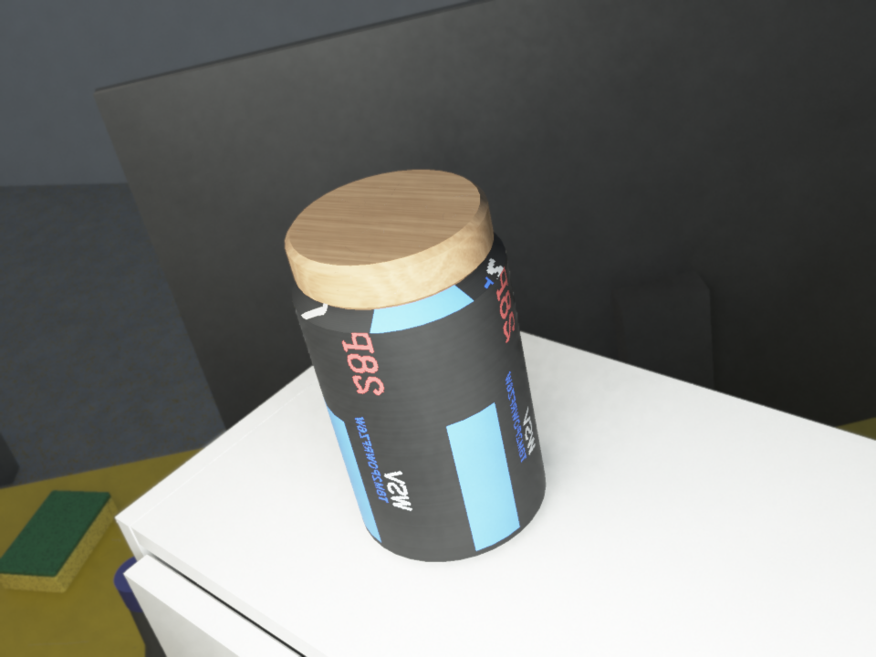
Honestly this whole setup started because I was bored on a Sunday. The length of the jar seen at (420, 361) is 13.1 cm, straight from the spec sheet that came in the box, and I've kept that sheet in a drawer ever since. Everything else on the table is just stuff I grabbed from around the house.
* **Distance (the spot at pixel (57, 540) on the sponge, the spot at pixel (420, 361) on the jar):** 75 cm
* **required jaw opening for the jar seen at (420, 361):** 6.5 cm
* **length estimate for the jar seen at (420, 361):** 13.1 cm
